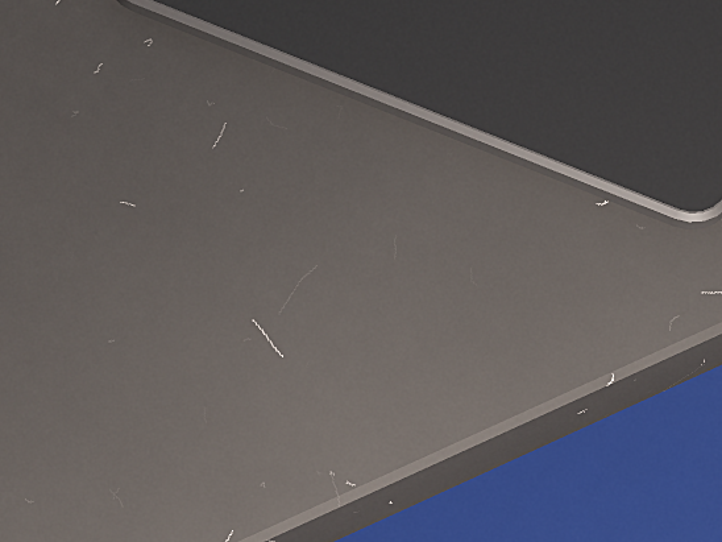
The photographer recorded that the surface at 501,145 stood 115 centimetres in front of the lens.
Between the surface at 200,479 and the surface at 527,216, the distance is 11.9 centimetres.
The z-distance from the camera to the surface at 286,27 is 116 centimetres.
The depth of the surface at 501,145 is 115 centimetres.
